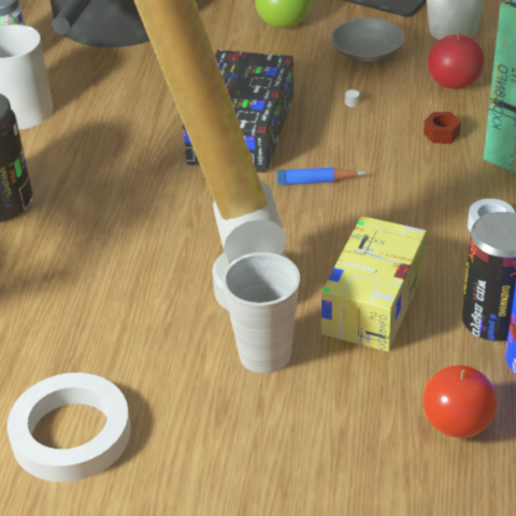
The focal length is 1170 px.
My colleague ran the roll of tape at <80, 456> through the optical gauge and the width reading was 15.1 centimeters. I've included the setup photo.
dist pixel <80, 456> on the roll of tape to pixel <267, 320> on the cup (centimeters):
29
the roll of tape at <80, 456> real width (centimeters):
15.1
